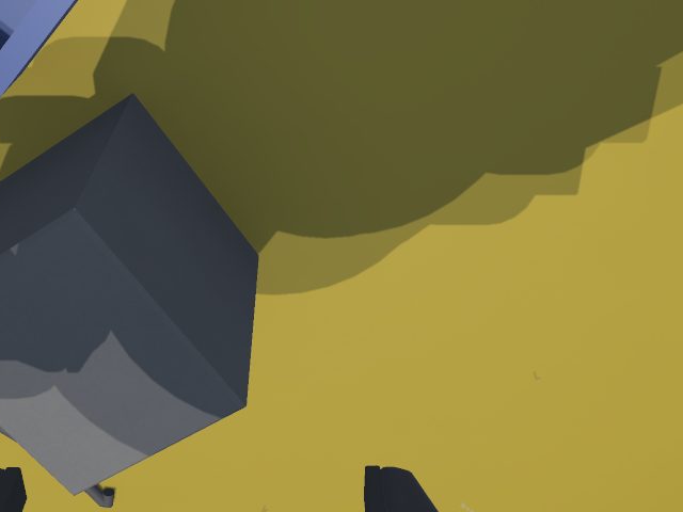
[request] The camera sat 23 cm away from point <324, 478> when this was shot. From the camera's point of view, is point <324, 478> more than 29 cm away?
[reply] no
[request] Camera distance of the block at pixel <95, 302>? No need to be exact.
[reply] 14 cm
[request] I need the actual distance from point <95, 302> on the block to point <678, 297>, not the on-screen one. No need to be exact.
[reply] 14 cm
